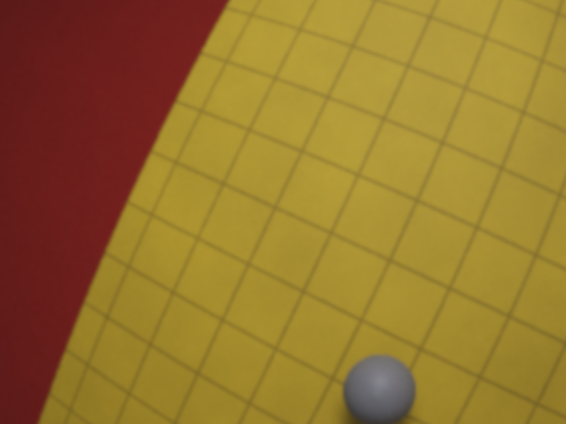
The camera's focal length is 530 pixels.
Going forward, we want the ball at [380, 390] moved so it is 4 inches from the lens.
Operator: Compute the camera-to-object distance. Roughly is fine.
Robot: 9 inches.
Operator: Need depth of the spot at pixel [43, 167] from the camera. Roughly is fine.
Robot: 44 inches.
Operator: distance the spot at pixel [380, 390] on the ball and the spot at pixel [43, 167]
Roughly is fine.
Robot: 42 inches.
